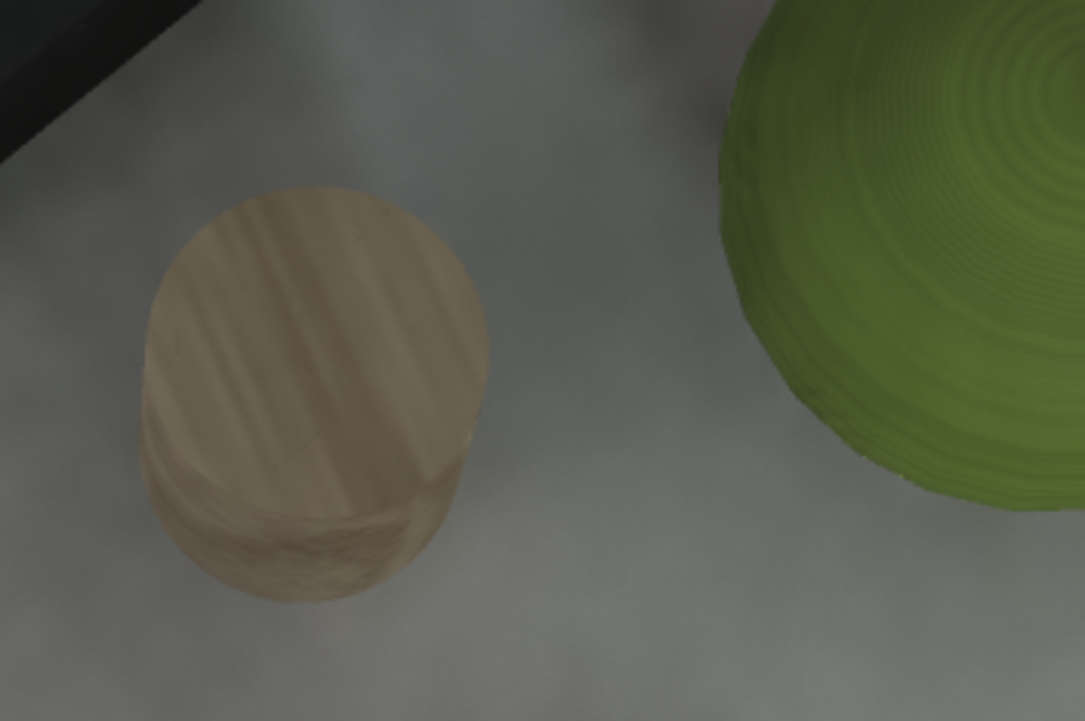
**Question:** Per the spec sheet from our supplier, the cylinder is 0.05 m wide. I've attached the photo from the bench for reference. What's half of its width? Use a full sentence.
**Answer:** That would be 0.025 m.

